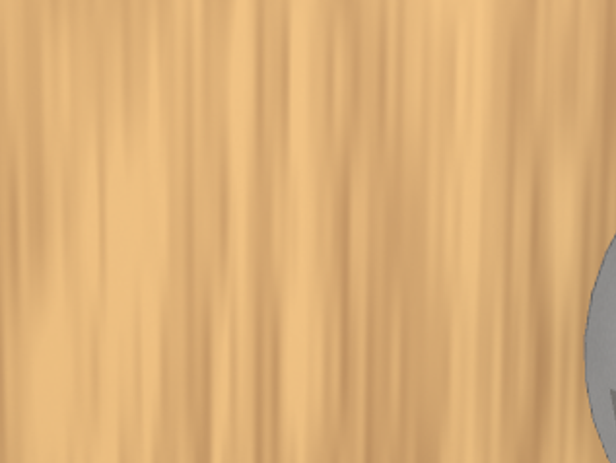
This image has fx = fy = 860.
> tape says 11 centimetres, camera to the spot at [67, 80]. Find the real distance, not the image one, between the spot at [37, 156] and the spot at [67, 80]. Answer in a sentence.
The direct distance between the spot at [37, 156] and the spot at [67, 80] works out to 1.1 centimetres.
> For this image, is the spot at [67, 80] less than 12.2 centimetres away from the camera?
yes
